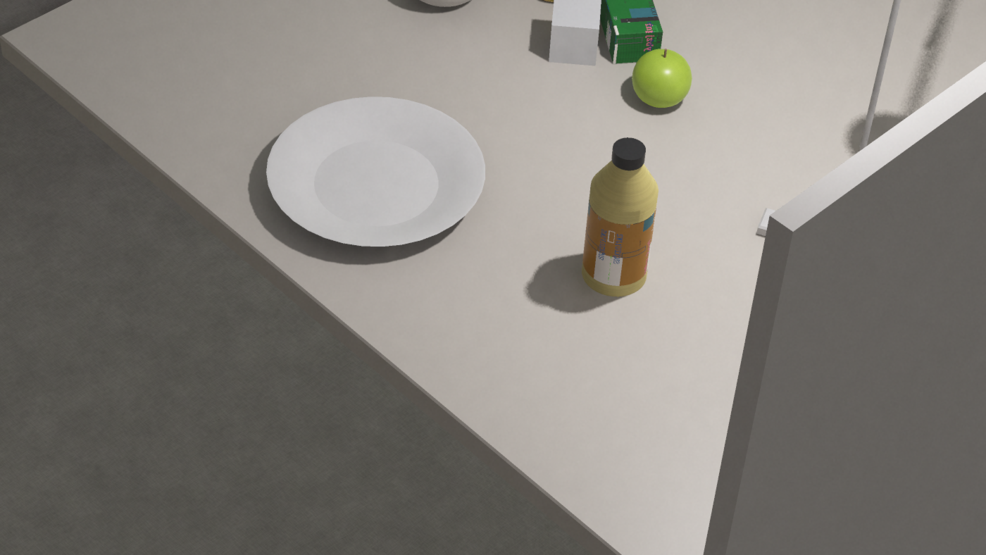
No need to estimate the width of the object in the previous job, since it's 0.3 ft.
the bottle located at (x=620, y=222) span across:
0.2 ft
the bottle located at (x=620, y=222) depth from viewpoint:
6 ft
